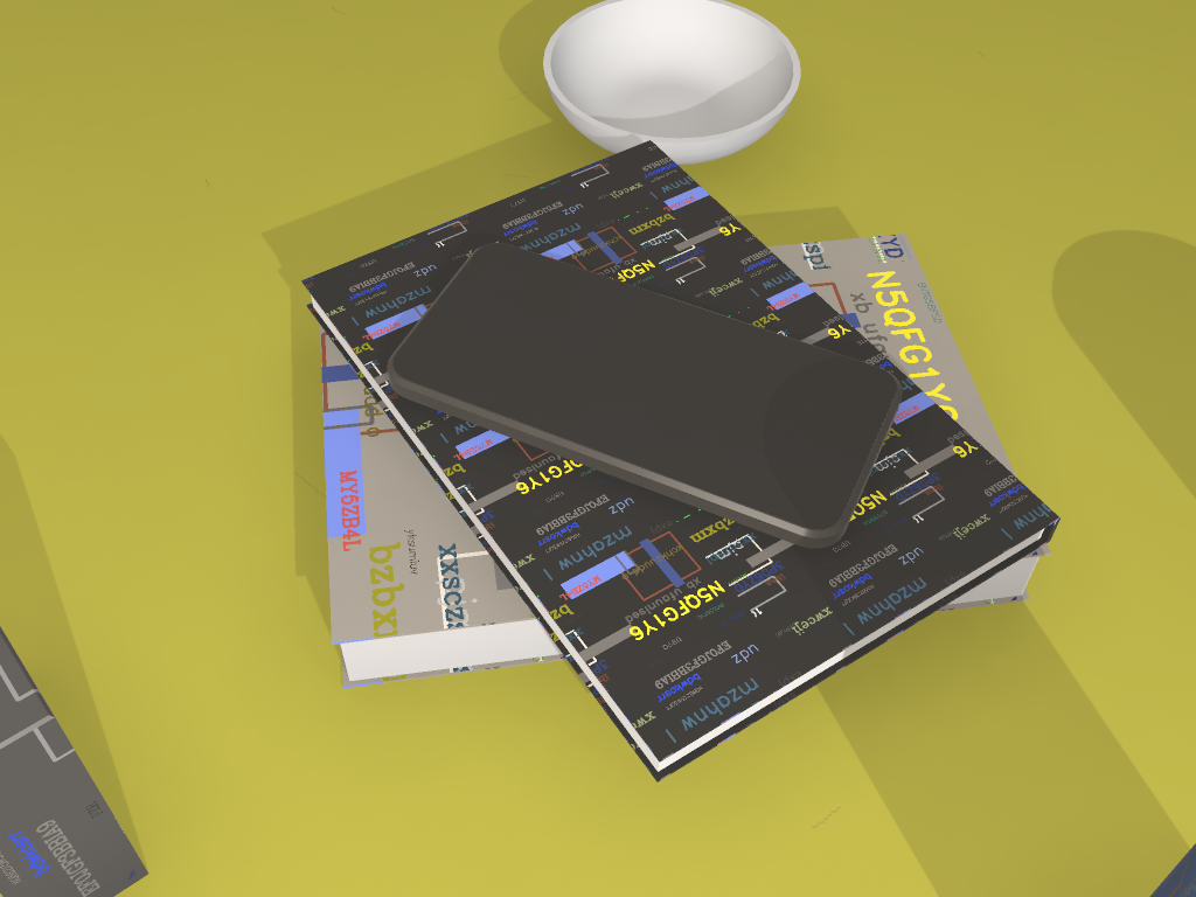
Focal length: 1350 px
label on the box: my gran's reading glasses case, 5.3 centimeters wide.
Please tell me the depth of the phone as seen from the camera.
40.9 centimeters
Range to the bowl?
58.4 centimeters
